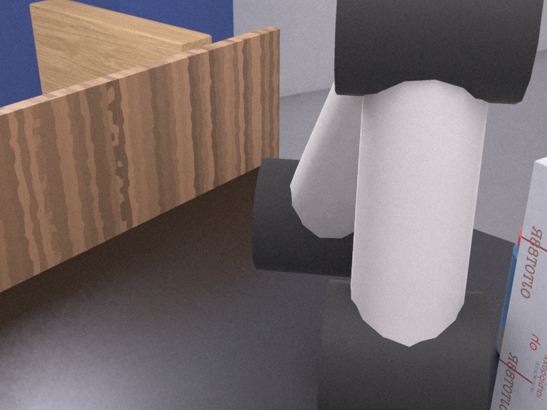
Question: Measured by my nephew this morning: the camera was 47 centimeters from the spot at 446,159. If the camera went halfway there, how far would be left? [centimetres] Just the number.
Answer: 23.5

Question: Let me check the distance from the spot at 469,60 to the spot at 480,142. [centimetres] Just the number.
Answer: 6.8

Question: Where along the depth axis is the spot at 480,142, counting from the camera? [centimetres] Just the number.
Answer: 48.7

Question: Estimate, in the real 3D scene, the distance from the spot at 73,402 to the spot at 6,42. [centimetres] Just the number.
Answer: 219.5

